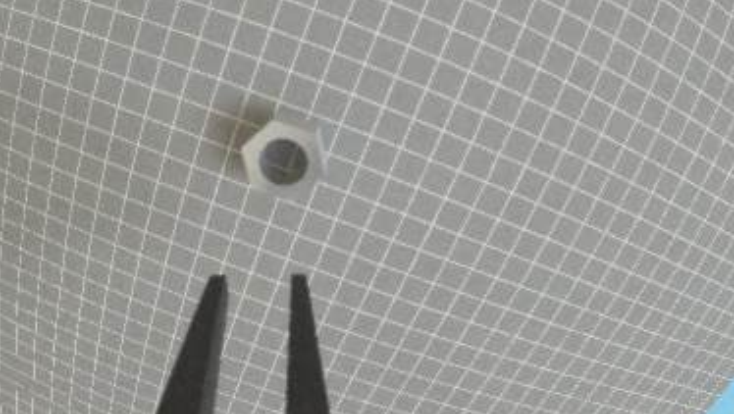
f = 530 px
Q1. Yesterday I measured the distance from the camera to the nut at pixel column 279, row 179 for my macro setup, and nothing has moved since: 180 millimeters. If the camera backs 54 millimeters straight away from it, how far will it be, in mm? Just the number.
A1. 234

